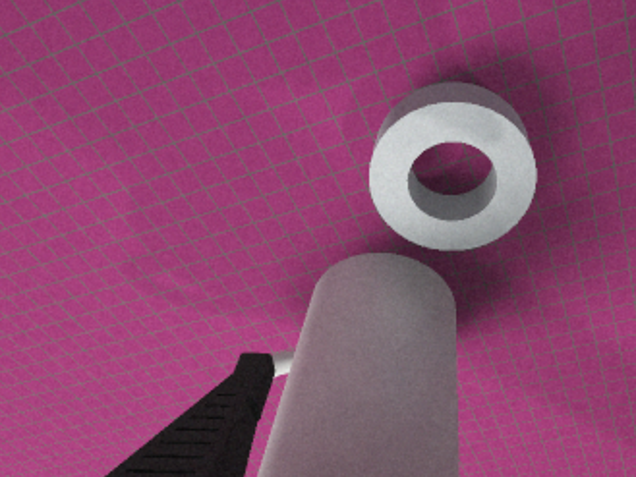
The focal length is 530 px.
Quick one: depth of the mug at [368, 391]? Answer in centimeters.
17.2 cm
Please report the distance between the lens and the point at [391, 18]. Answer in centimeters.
17.8 cm
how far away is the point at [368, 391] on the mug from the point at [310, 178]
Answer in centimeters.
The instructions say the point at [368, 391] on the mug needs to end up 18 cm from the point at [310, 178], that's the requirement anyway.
8.9 cm
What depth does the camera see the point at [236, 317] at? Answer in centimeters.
27.2 cm
